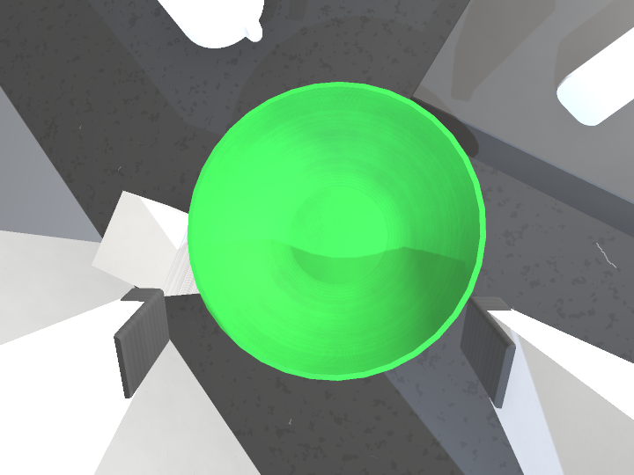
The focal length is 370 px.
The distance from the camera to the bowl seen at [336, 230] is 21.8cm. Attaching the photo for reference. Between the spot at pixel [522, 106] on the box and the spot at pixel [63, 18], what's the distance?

It comes to 32.3cm.

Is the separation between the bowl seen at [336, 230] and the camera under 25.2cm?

Yes

